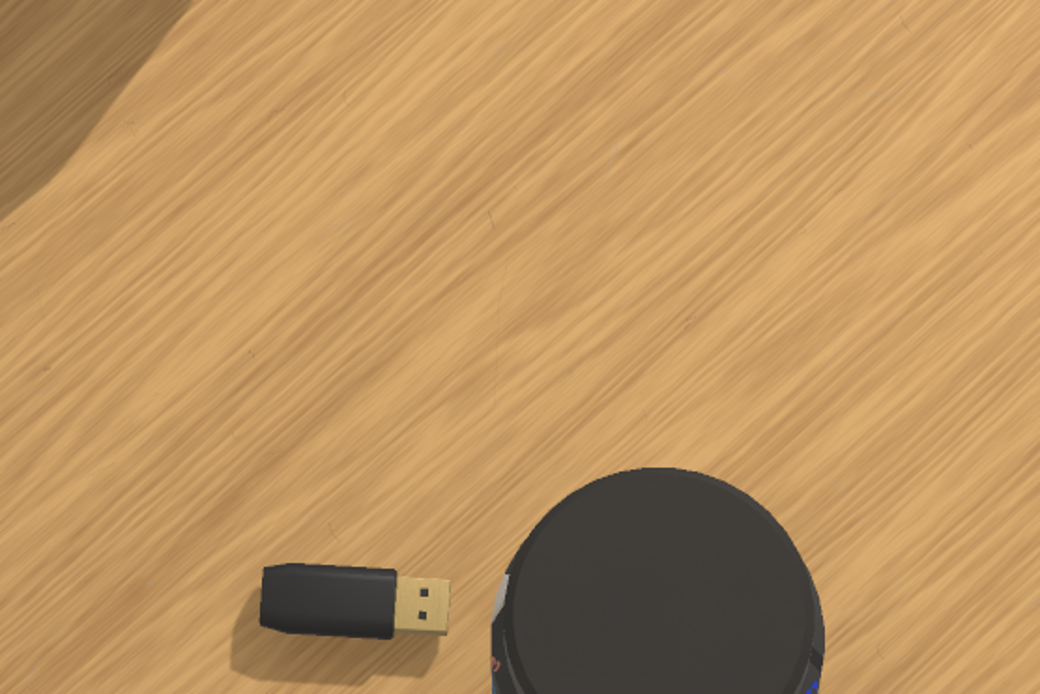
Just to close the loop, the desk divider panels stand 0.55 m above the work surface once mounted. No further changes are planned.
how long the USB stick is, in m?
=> 0.04 m
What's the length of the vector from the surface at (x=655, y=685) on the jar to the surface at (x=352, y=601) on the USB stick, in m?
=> 0.15 m
